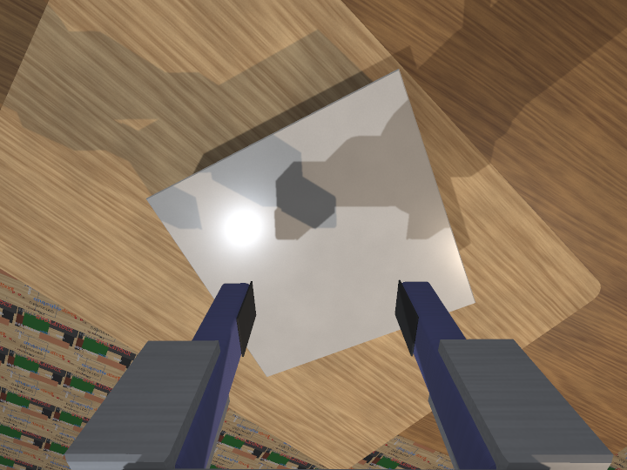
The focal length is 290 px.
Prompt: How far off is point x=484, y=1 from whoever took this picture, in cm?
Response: 19.8 cm

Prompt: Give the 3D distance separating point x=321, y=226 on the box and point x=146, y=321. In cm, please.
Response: 22.7 cm

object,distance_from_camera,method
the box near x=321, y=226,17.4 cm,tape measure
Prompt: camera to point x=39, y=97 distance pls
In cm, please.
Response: 20.8 cm

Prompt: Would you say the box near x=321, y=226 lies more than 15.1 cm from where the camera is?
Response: yes

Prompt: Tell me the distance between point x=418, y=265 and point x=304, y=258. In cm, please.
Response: 7.2 cm

